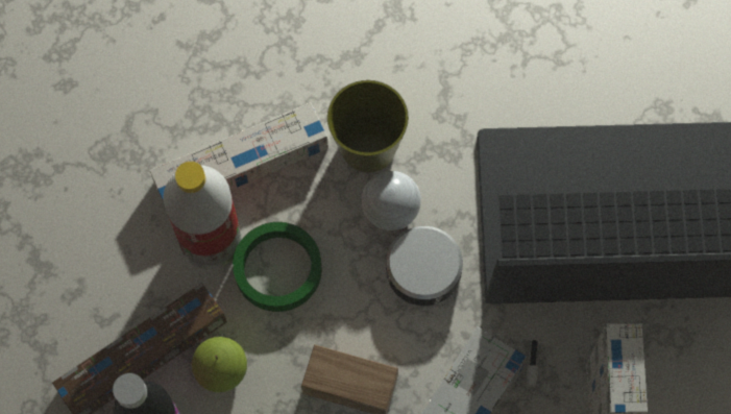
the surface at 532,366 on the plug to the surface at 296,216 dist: 0.32 m
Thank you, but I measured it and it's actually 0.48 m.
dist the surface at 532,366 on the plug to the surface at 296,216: 0.48 m
